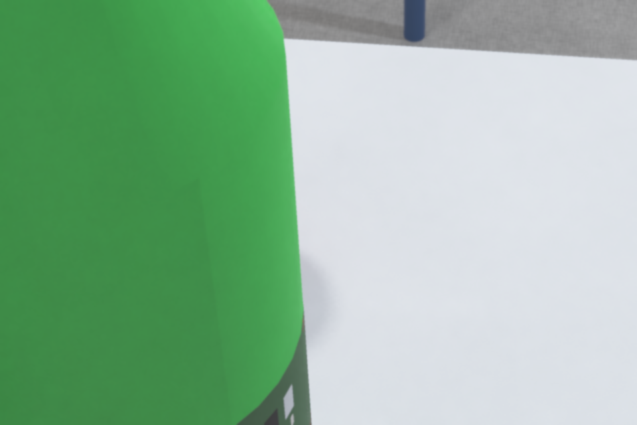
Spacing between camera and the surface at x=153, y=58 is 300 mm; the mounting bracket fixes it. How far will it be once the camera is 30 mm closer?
270 mm
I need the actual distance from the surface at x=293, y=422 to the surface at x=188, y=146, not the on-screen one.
122 mm
